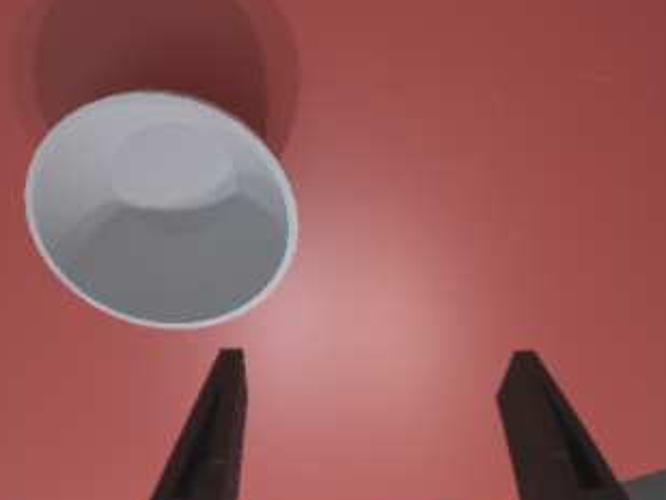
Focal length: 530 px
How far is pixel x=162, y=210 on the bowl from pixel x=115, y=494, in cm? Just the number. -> 27
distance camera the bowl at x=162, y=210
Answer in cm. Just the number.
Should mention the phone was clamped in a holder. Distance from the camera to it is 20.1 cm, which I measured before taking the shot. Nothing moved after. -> 20.1
